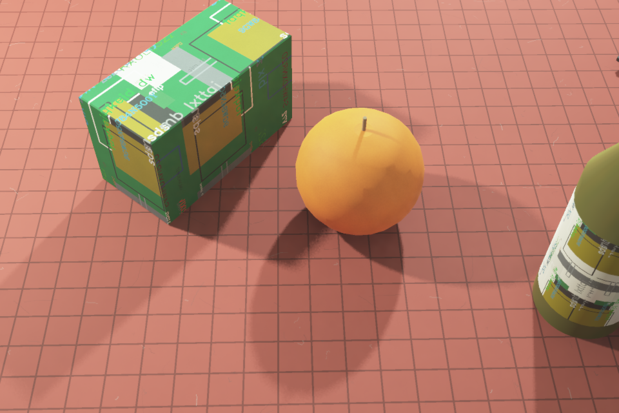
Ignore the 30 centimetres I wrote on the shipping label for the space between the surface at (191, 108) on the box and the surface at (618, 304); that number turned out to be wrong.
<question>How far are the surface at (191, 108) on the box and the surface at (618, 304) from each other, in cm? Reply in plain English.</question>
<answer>approx 27.7 centimetres</answer>
